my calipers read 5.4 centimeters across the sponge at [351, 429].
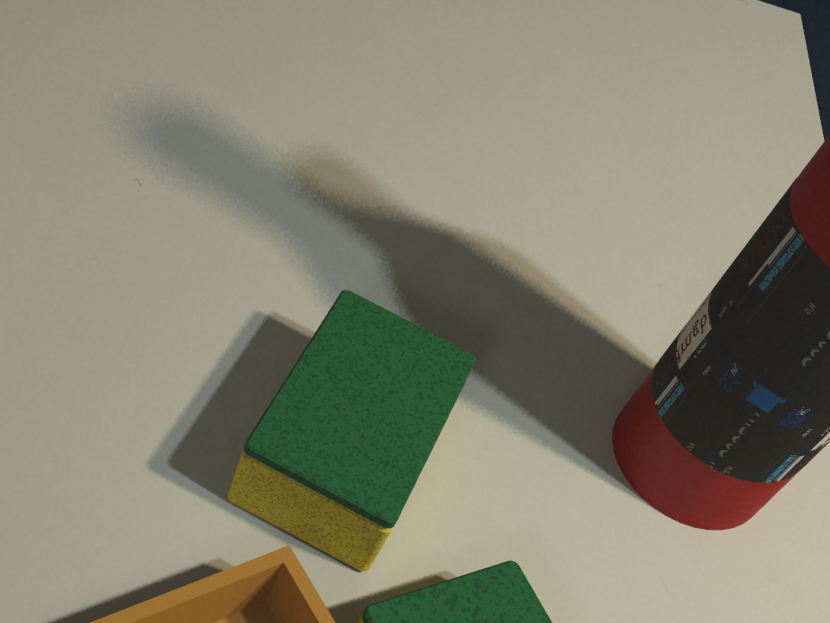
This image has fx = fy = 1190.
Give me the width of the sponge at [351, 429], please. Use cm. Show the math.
Real span = 5.4 cm (given)
No estimate is needed, so the answer is 5.4 cm.
